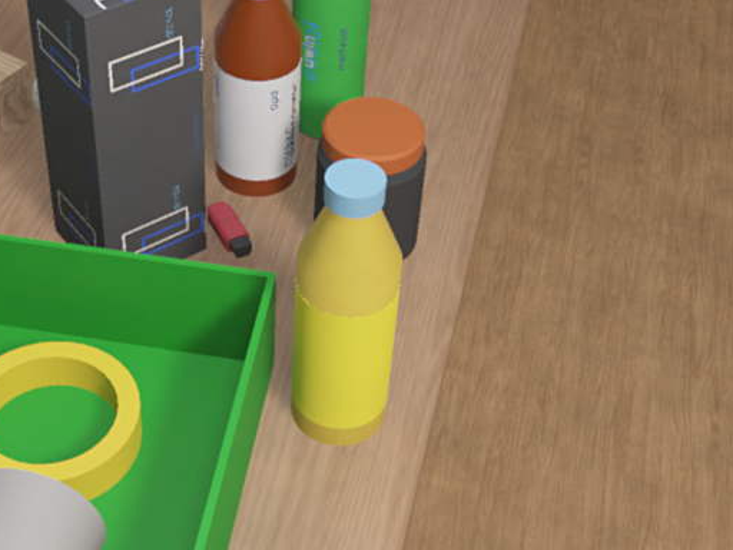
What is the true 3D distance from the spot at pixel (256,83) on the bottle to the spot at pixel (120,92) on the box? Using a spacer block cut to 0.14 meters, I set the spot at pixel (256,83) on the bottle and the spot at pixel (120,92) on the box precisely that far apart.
0.14 meters
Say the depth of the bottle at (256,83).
approximately 0.94 meters
